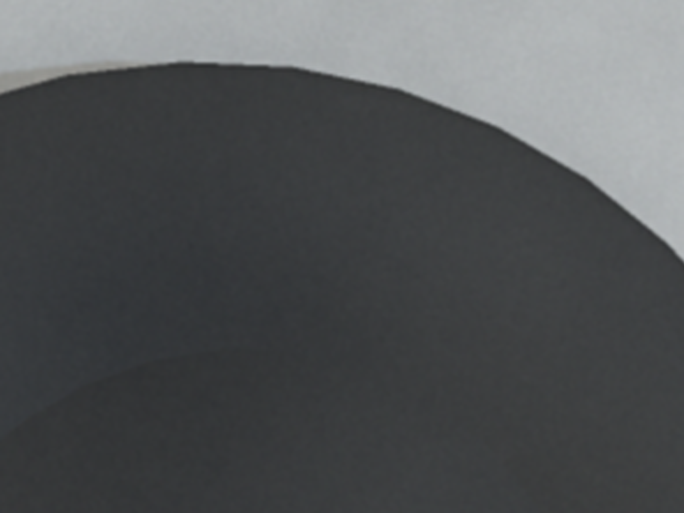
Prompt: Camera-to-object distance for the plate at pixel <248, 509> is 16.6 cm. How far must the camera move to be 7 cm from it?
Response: 9.6 cm

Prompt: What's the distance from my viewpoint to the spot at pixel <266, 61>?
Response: Approx. 19.1 cm

